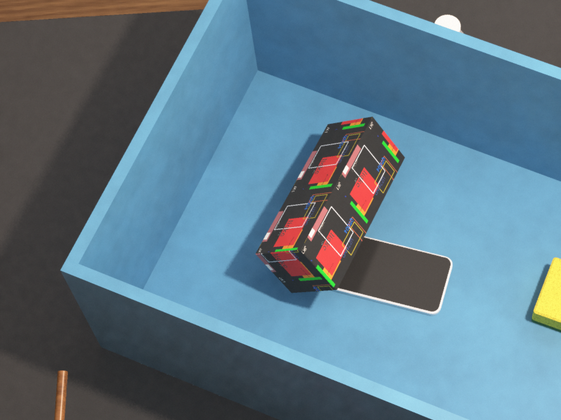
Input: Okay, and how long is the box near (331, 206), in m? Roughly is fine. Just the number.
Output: 0.2
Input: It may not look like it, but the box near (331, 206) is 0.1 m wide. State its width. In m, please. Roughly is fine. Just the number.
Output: 0.1
